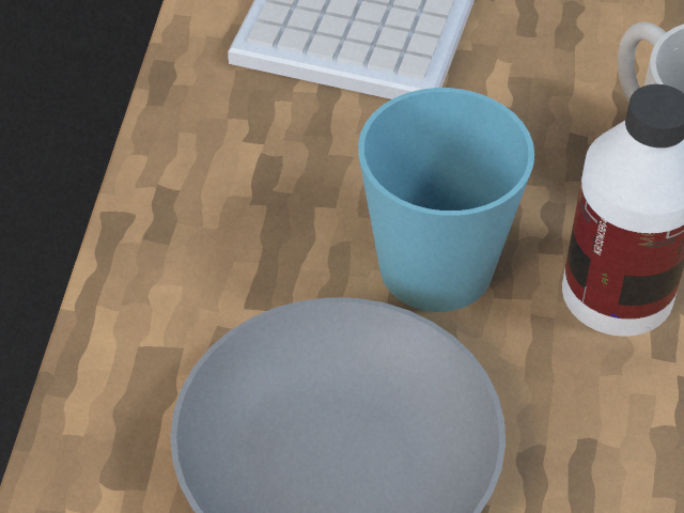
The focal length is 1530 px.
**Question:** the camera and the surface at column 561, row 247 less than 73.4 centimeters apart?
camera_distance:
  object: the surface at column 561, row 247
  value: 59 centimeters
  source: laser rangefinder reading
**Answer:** Yes

